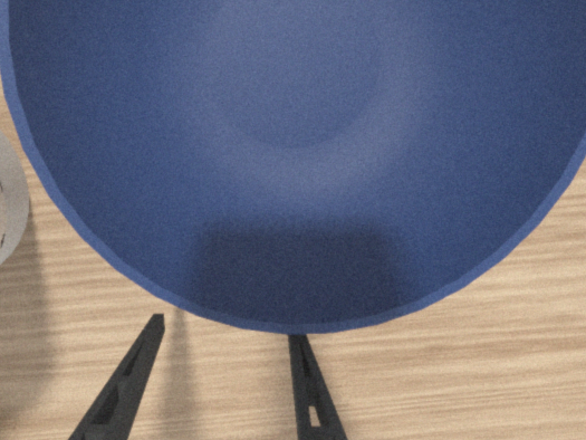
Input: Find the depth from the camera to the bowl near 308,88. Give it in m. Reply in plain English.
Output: The distance between the lens and the bowl near 308,88 is 0.138 m.
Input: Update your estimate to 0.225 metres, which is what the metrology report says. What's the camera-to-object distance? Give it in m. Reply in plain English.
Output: The camera sees the bowl near 308,88 at a depth of 0.225 m.
